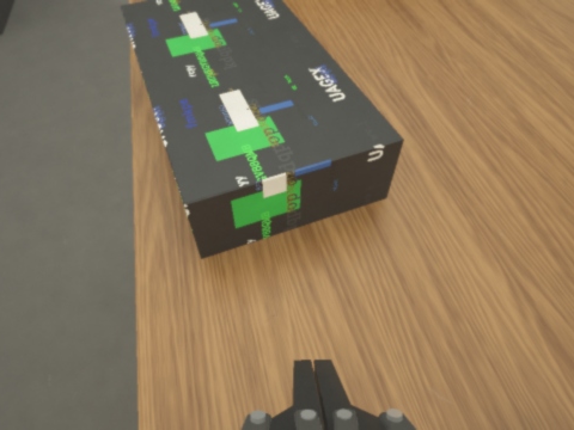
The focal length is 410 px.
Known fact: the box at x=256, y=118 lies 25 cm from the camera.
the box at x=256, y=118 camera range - 25 cm
